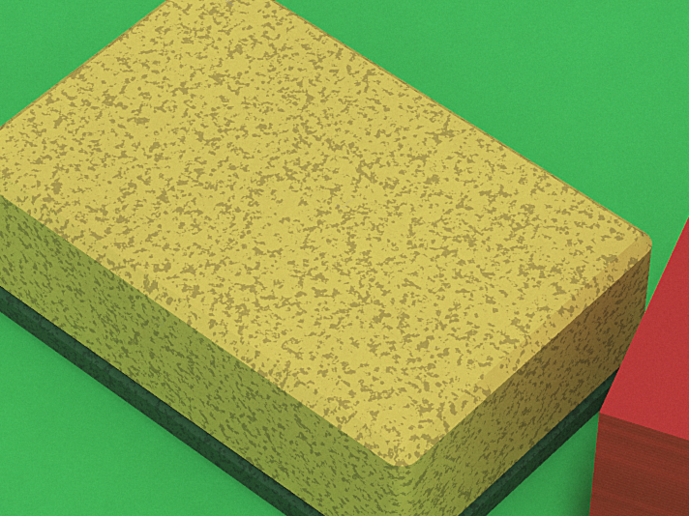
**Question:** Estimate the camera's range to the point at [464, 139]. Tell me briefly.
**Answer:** 56.1 cm.

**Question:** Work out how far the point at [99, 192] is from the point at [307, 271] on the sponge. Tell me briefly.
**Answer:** Around 3.6 cm.

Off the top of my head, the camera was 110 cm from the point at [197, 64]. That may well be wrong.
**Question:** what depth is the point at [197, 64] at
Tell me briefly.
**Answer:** The depth is 57.2 cm.

